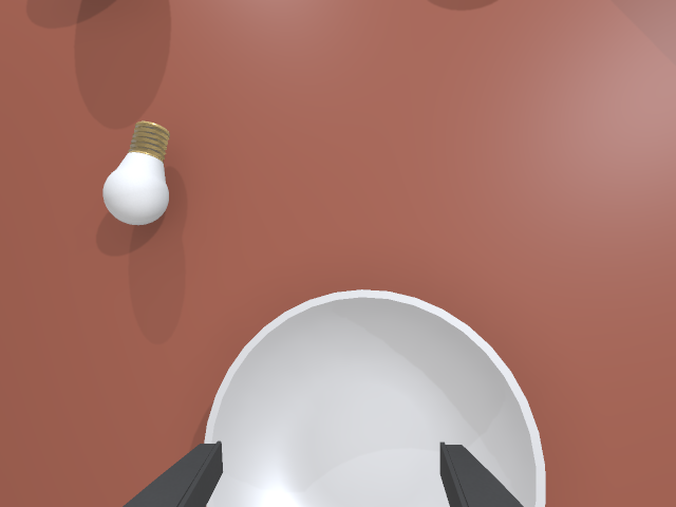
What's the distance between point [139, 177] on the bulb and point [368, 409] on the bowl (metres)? Around 0.146 meters, point to point.
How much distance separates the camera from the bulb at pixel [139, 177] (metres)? Somewhere near 0.199 meters.
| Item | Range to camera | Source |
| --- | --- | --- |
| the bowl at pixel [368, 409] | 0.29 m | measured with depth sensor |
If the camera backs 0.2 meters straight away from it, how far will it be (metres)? That comes to 0.49 meters.
